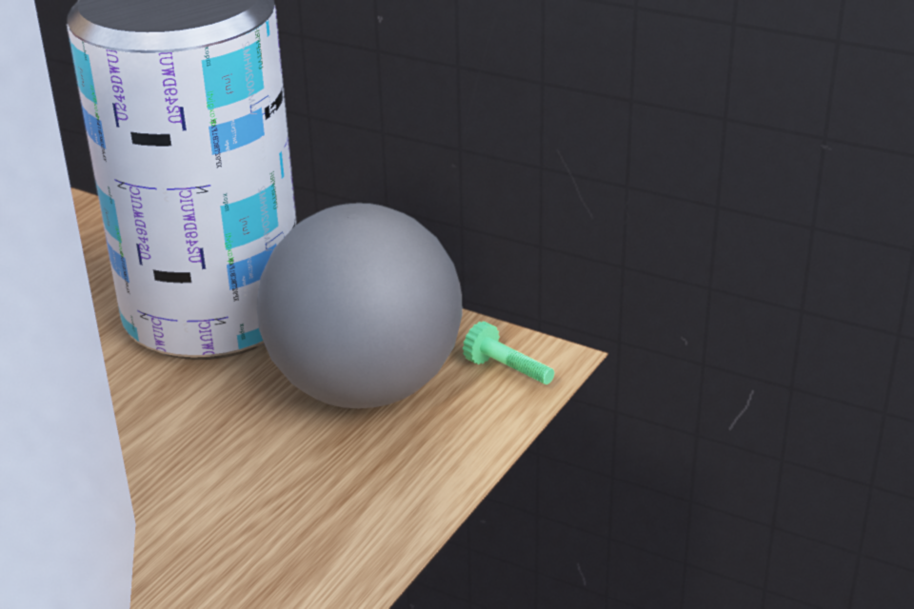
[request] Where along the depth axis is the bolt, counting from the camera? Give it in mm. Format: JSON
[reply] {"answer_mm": 486}
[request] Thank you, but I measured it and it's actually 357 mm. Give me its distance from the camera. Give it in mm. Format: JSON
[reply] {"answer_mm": 357}
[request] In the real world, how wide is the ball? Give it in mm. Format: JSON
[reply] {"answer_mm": 47}
